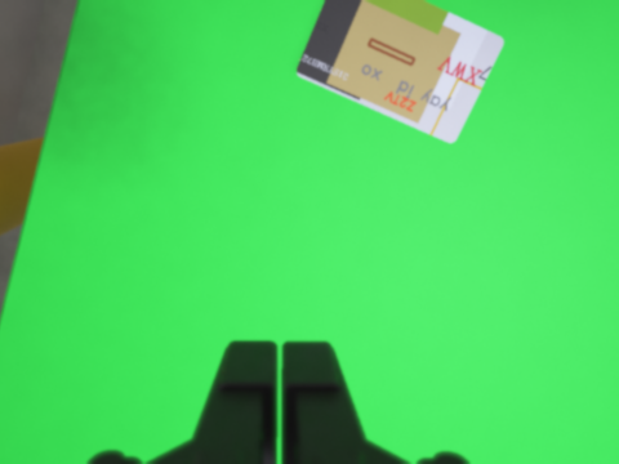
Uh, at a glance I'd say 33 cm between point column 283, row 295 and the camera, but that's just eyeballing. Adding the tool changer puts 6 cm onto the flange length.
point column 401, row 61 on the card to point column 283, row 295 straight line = 13 cm
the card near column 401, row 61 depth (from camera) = 27 cm
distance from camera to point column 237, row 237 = 29 cm
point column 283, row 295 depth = 30 cm
